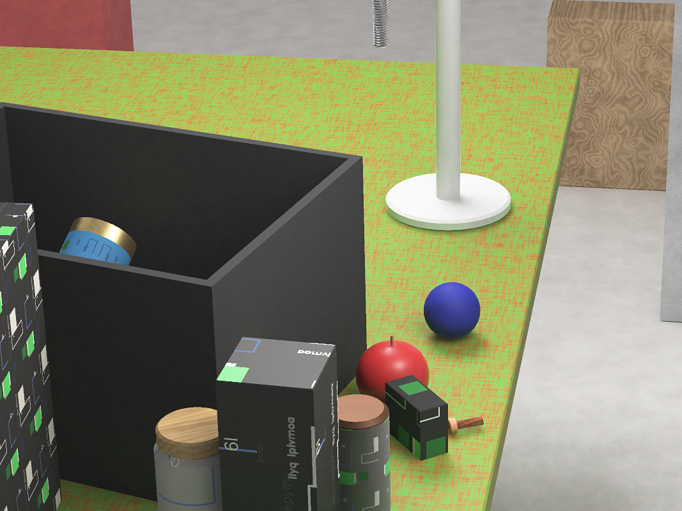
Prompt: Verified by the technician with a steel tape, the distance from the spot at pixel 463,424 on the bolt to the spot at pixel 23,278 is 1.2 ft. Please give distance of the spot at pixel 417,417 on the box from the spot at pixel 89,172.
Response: around 1.2 ft

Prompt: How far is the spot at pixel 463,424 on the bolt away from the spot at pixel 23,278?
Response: 1.2 ft

